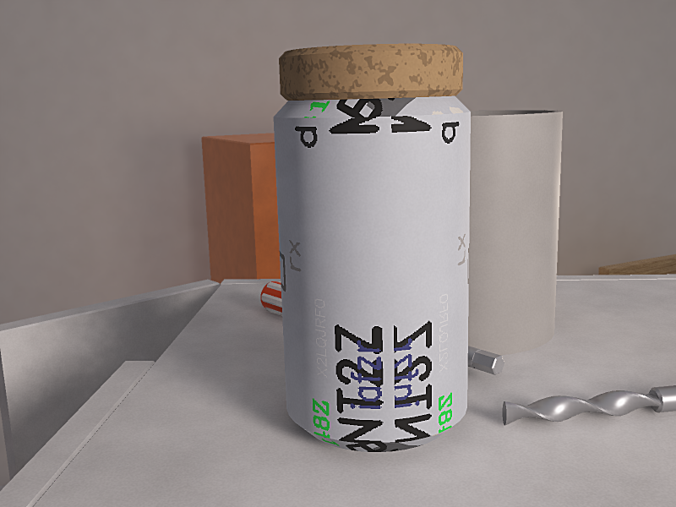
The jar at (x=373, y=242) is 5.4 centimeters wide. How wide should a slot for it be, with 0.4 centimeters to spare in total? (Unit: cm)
Going by the figure you gave, it's 5.8 centimeters.

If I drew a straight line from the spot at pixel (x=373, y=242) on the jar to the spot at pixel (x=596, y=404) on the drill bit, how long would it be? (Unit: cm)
Straight line: 9.3 centimeters.

